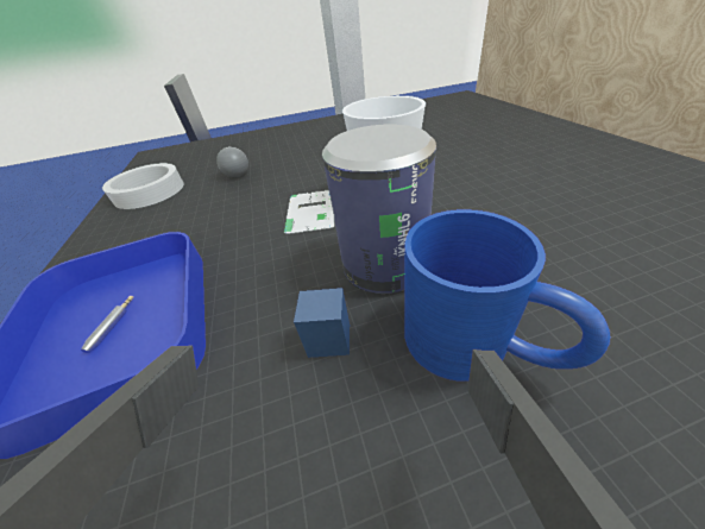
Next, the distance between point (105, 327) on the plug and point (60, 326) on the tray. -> 5.3 centimeters
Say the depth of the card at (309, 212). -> 34.4 centimeters
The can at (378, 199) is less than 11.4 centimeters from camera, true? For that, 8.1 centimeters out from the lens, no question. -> yes
